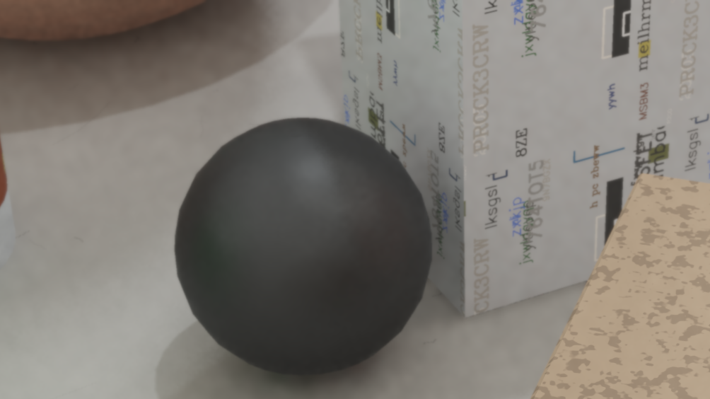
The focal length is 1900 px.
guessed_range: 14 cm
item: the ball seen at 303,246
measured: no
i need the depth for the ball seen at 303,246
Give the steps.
Real size ~ 5.5 cm
Endpoints: (175, 246), (431, 246)
Apparent size = 431 - 175 = 256 px
Distance from the camera = focal length * real size / apparent size = 1900 * 5.5 / 256 = 40.8 cm
